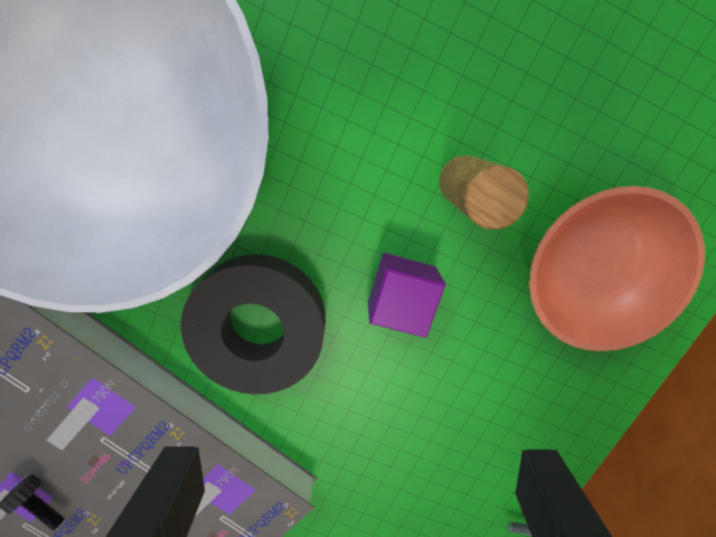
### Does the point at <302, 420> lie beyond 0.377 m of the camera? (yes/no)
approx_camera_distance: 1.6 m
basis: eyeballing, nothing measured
No

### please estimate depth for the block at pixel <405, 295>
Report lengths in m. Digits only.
0.212

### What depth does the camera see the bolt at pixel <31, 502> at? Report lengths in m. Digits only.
0.24

